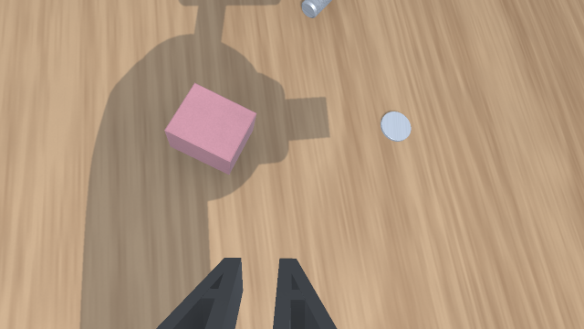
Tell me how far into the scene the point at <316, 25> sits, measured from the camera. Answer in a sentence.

The camera is 9.3 inches from the point at <316, 25>.

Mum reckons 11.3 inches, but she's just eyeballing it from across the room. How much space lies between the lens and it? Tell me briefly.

9.3 inches.

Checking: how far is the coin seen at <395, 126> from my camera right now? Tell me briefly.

8.7 inches from the camera.

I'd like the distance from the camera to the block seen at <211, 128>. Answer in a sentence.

I'd estimate 7 inches.

